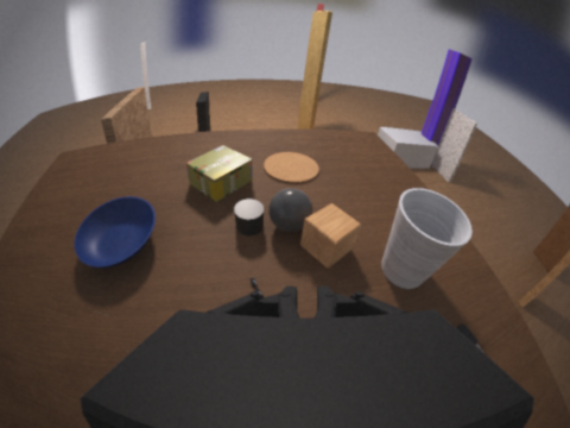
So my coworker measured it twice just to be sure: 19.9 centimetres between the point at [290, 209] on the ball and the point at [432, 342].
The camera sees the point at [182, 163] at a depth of 35.7 centimetres.
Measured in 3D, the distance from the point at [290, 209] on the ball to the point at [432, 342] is 19.9 centimetres.
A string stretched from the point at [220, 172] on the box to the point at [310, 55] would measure 160.8 centimetres.
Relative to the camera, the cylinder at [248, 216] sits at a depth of 24.8 centimetres.
